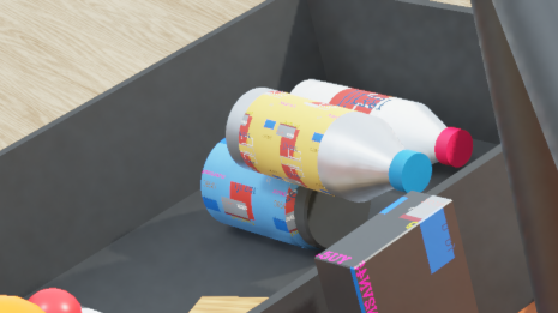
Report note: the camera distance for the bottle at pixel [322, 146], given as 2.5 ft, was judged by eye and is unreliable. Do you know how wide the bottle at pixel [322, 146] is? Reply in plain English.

The bottle at pixel [322, 146] measures 0.2 ft across.

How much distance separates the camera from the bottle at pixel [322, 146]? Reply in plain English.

The depth of the bottle at pixel [322, 146] is 5 ft.

